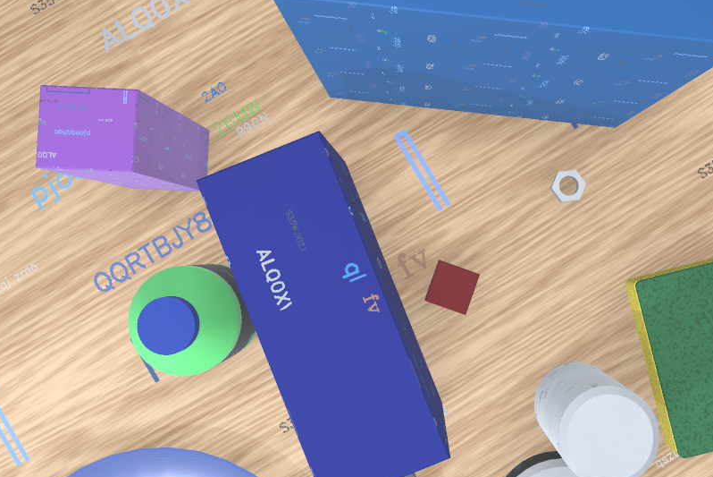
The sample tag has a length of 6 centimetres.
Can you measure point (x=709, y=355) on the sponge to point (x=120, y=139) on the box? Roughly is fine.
37 centimetres.
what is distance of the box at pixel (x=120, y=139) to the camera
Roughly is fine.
55 centimetres.
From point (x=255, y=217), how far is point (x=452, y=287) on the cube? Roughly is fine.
20 centimetres.
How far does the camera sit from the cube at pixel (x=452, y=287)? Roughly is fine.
70 centimetres.
